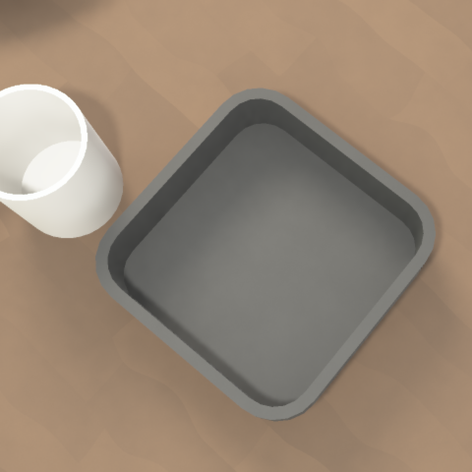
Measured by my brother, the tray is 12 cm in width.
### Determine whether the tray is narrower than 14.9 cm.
Yep.

